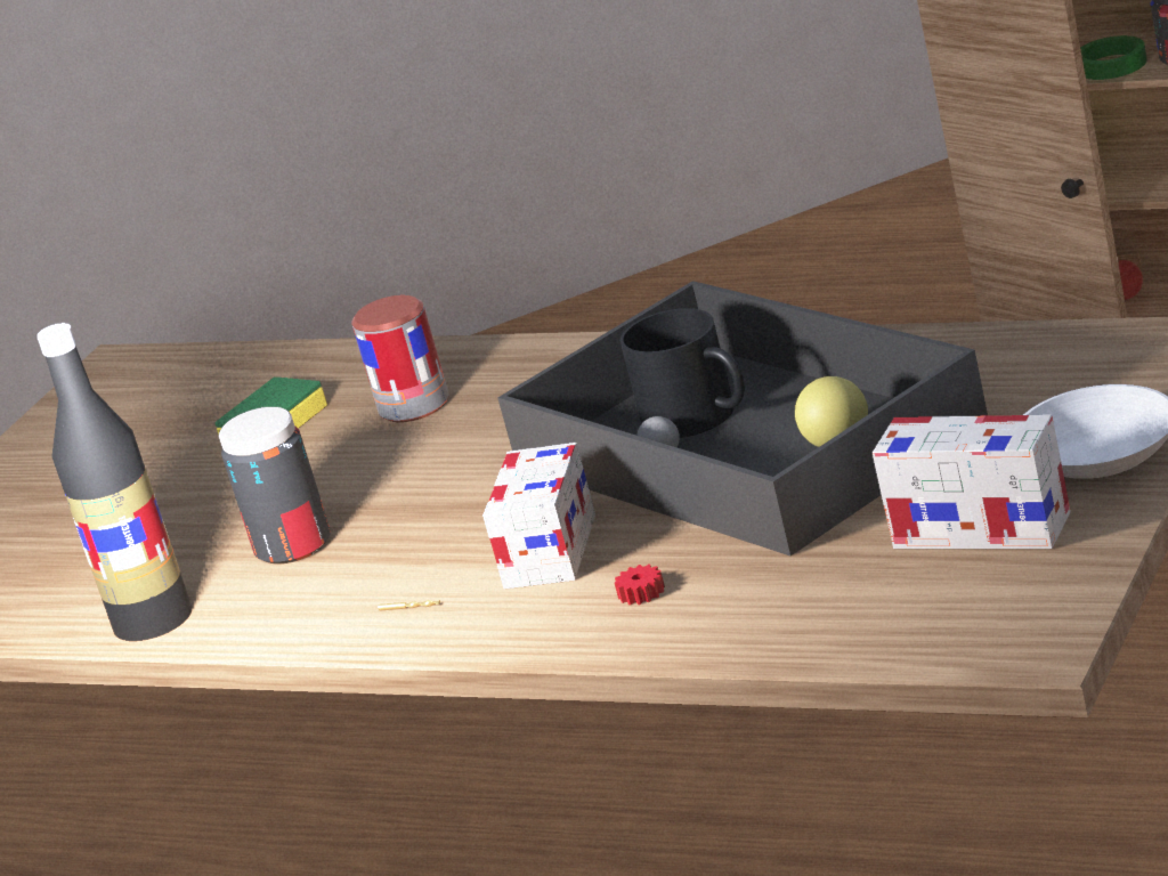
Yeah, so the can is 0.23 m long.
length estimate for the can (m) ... 0.23
